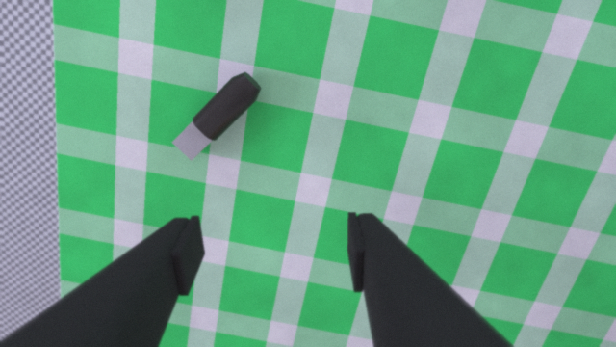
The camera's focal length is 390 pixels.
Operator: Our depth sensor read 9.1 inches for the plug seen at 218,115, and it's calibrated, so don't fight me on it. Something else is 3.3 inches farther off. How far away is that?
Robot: That would be 12.4 inches.
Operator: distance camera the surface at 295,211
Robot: The depth is 10.6 inches.
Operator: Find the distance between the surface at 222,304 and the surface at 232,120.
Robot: I get 5.9 inches.
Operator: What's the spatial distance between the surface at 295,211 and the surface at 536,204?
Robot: 6.4 inches
